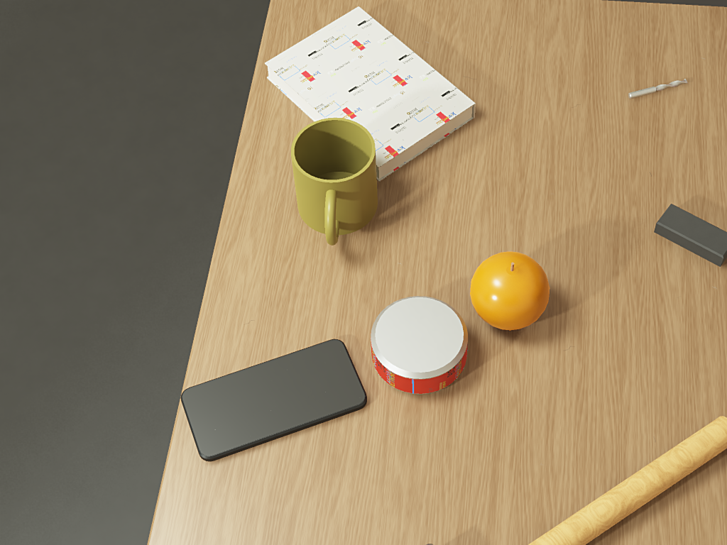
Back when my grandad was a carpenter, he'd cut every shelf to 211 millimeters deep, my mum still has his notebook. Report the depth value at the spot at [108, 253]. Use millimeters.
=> 2118
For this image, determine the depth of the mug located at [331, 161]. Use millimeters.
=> 1223
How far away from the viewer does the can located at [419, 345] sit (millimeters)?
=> 1084
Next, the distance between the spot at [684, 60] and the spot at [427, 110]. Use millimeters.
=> 285
